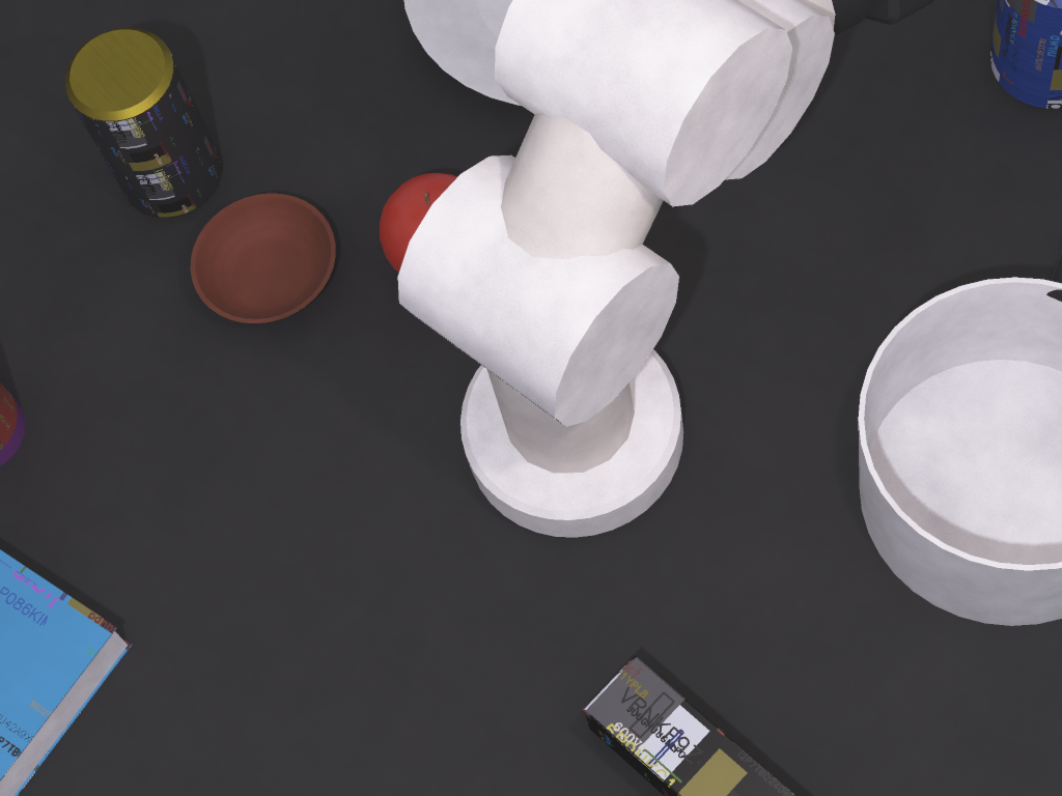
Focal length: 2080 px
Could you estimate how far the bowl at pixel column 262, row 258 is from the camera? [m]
1.3 m
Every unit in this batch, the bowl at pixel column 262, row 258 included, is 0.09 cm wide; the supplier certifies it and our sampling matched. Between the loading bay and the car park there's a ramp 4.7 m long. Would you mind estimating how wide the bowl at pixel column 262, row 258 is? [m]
I think there's been a mix-up: it looks like 0.09 m, not 0.09 cm.
